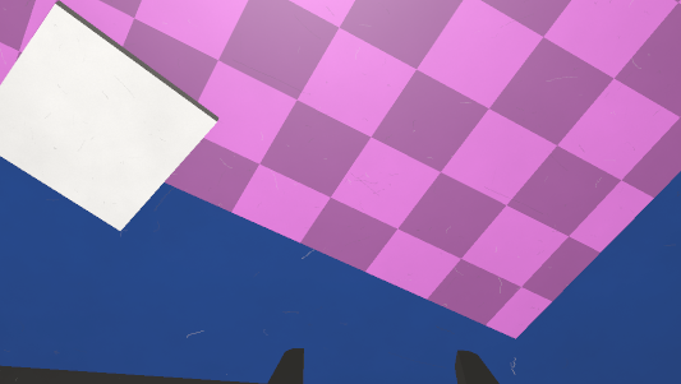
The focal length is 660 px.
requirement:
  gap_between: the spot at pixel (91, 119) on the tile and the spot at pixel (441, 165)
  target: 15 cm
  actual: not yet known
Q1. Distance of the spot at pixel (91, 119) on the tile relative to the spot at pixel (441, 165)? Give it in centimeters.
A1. 20.5

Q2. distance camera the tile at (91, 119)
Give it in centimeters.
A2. 37.4

